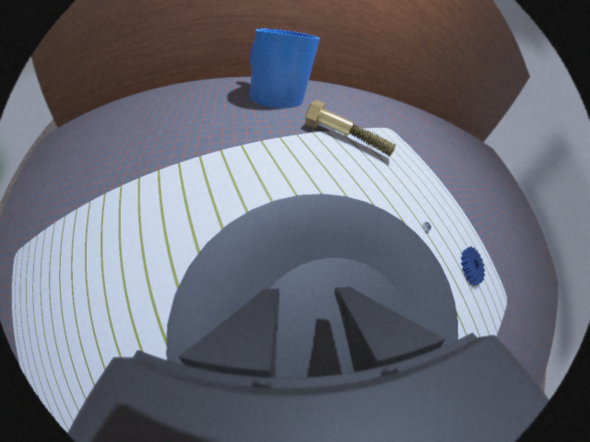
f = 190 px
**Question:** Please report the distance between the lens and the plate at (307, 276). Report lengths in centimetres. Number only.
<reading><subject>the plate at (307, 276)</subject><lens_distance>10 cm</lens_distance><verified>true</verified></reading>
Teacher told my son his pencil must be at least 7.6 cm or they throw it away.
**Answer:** 10

